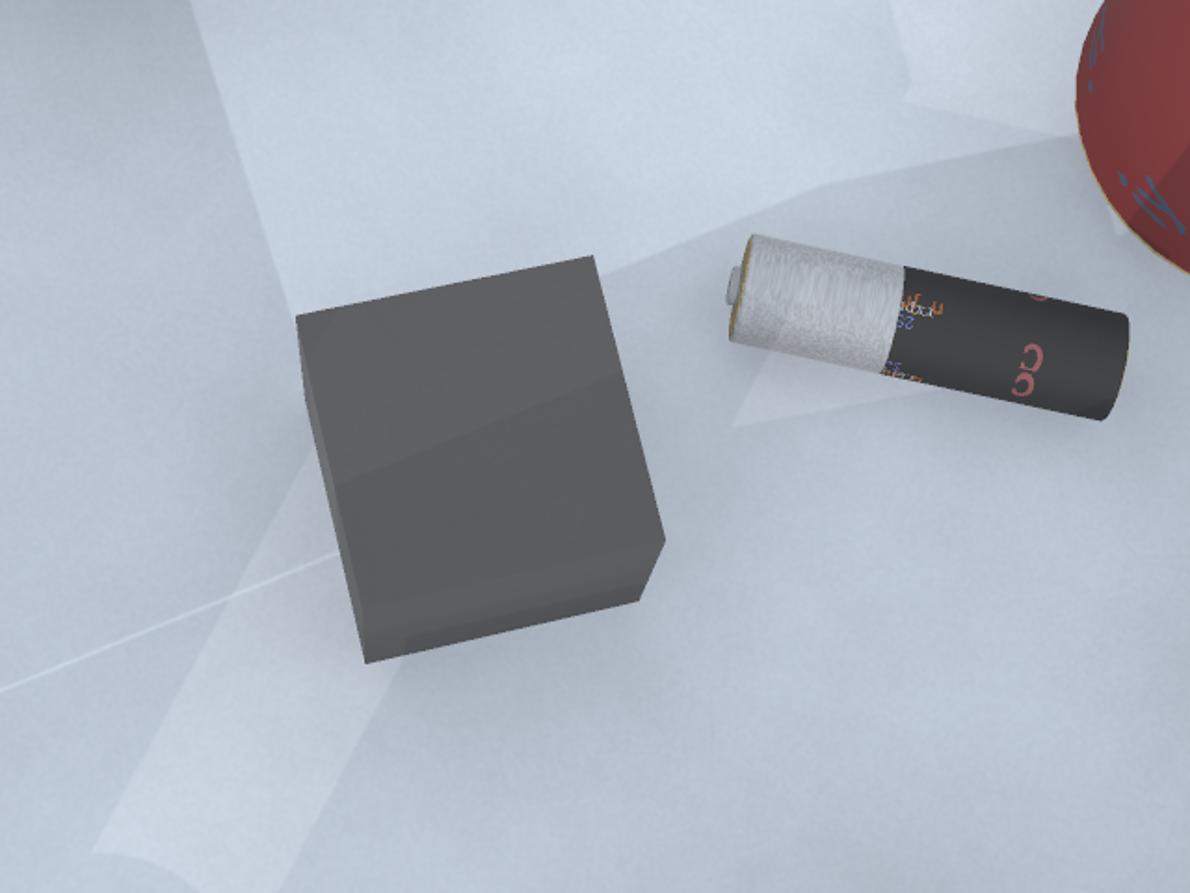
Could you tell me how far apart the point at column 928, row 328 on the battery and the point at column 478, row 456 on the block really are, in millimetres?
Roughly 65 mm

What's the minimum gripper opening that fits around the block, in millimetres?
Roughly 36 mm

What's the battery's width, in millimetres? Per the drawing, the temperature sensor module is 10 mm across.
Roughly 14 mm

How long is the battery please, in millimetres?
Roughly 51 mm

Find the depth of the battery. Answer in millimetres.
Roughly 336 mm

